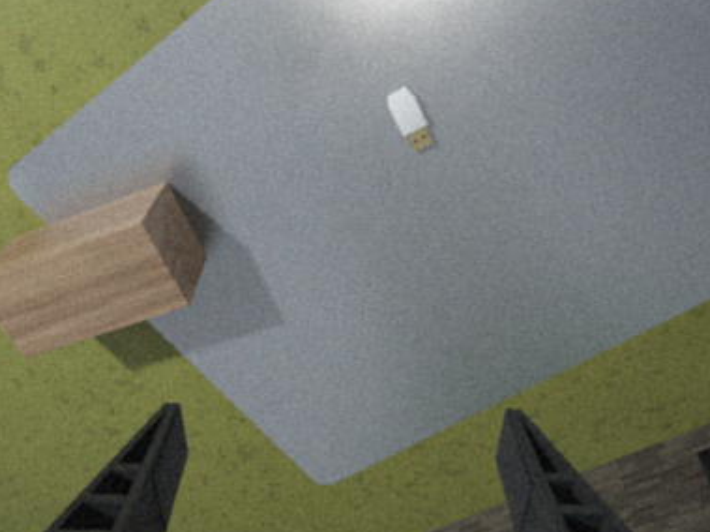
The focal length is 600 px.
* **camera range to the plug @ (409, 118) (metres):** 0.357
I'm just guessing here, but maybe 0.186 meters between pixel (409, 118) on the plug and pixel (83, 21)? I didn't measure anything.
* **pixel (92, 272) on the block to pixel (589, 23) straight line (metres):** 0.313
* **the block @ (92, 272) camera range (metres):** 0.337
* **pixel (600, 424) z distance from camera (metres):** 0.493
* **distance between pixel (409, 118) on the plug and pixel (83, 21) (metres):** 0.192
